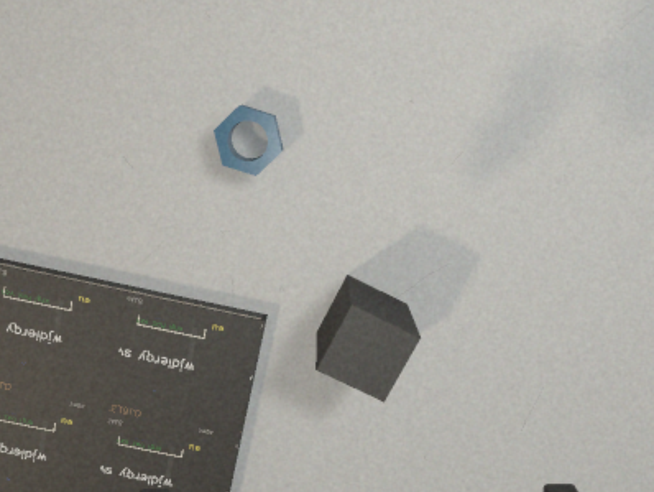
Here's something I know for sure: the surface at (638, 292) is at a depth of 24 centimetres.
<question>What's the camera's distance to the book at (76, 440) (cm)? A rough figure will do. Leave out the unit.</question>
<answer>24</answer>
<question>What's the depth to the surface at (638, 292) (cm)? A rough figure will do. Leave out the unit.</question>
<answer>24</answer>
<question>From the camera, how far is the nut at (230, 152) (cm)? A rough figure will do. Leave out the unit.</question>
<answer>22</answer>
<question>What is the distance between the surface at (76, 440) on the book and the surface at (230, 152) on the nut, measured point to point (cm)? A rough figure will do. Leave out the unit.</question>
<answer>12</answer>
